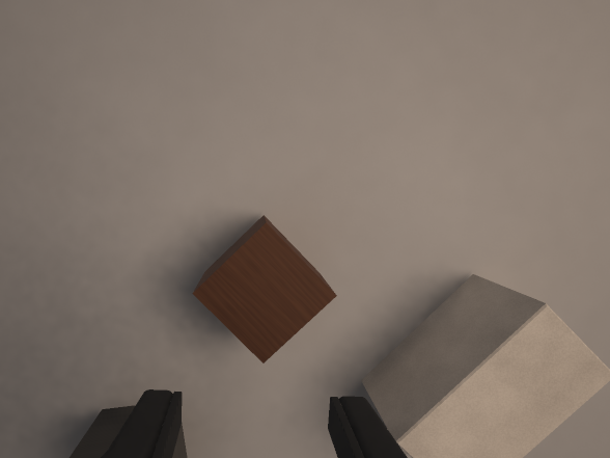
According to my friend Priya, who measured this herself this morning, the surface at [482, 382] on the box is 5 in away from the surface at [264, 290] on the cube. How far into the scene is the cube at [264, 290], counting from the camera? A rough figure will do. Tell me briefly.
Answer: 9 in.
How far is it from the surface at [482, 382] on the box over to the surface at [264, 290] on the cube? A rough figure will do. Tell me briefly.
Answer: No need to estimate: it's 5 in.
